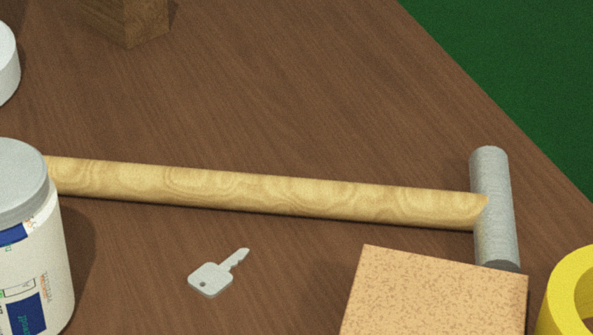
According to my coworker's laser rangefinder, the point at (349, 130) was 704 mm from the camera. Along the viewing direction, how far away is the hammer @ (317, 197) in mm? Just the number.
613
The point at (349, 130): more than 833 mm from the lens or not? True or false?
False.
